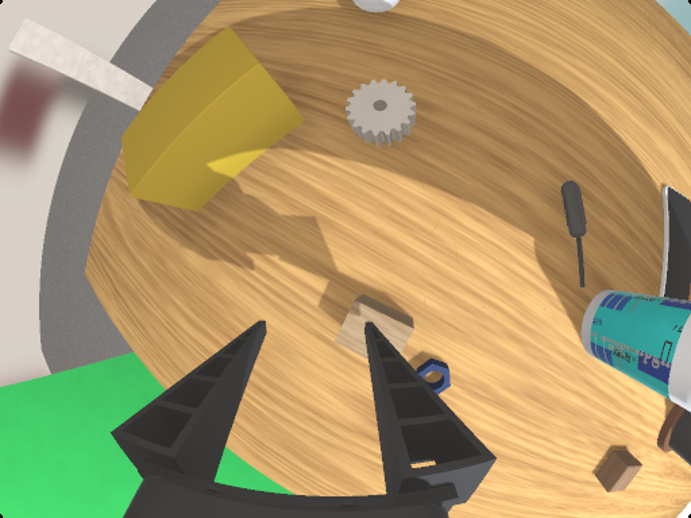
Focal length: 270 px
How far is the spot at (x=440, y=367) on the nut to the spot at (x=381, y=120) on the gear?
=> 19.7 centimetres.
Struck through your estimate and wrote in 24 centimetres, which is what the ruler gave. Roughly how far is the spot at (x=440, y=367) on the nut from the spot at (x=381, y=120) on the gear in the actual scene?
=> 24 centimetres.
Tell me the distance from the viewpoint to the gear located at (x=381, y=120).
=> 23.1 centimetres.
